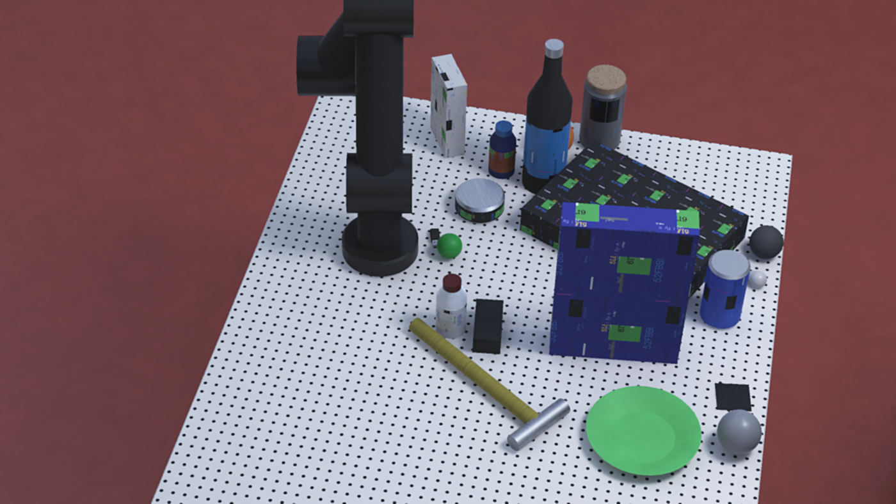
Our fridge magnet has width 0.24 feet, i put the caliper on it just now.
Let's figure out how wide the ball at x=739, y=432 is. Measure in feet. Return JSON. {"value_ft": 0.2}
